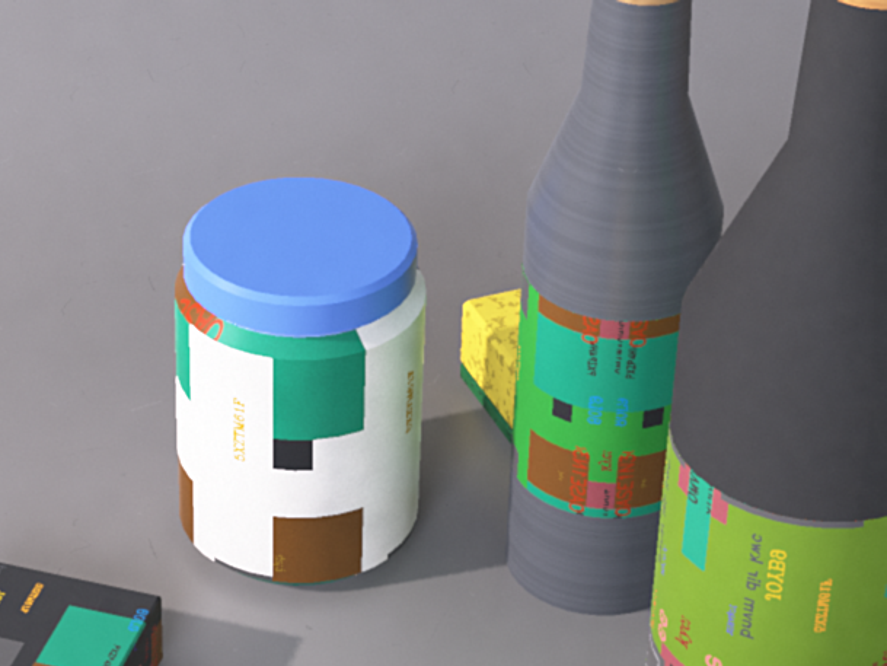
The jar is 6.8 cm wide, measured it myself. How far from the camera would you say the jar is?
Roughly 77.6 cm
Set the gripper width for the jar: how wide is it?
6.8 cm
